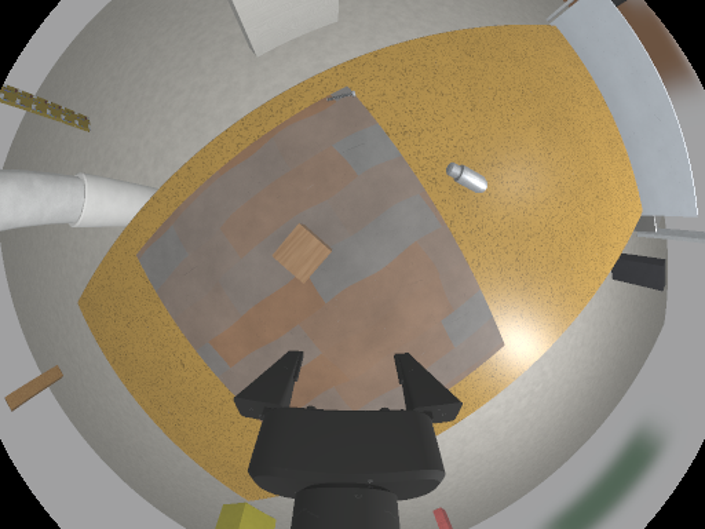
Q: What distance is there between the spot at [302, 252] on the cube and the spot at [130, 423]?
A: 265.5 centimetres
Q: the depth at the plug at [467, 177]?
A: 23.5 centimetres
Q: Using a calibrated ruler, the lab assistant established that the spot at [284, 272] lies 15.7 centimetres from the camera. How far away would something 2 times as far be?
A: 31.4 centimetres
